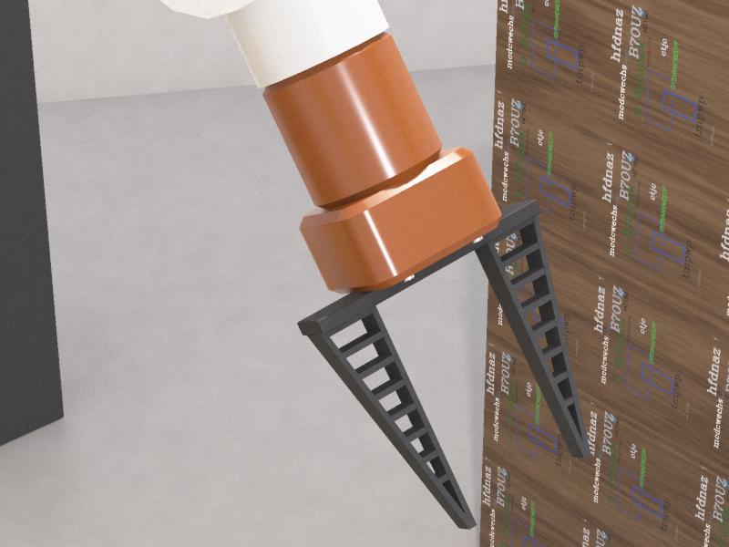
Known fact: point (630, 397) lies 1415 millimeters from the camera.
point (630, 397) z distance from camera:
1415 millimeters
